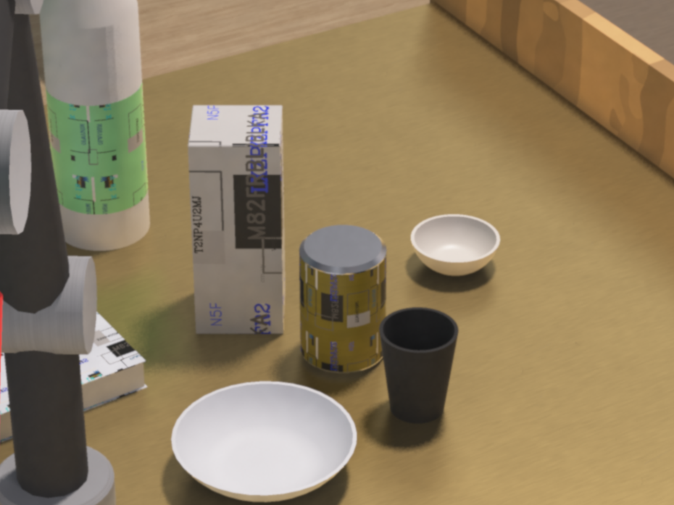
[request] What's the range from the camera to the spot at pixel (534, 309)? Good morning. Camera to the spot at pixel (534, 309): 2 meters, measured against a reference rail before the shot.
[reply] 2 meters
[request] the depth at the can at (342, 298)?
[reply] 1.87 meters
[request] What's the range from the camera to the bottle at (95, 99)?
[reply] 1.99 meters
